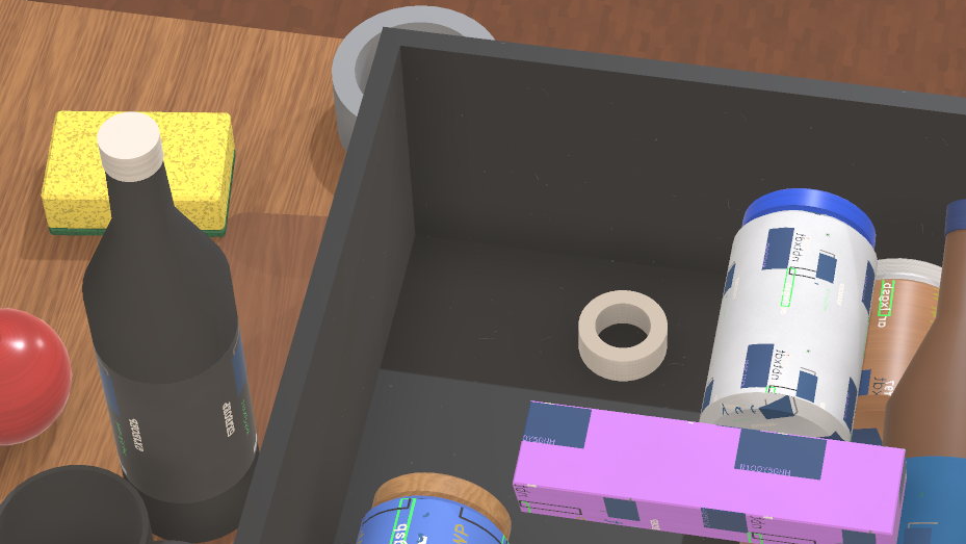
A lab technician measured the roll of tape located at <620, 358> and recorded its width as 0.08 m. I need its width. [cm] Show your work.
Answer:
Physical size ≈ 8.0 cm (given)
No estimate is needed, so the answer is 8.0 cm.
